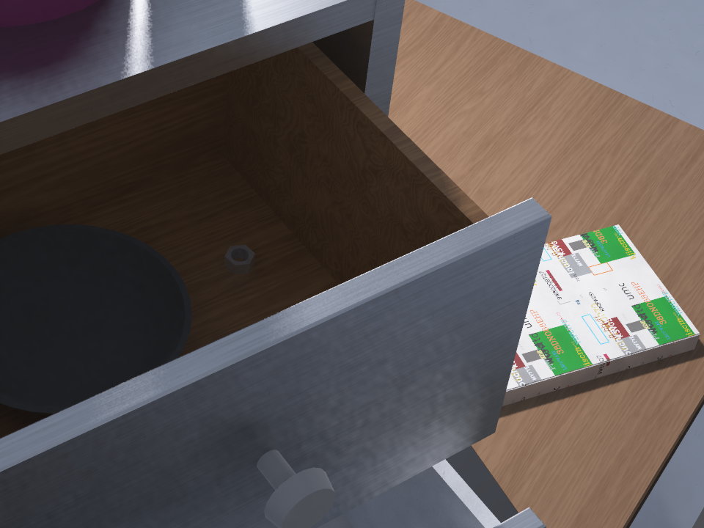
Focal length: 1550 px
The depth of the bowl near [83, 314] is 71.4 centimeters.
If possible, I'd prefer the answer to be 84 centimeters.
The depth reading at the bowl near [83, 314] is 71.4 centimeters.
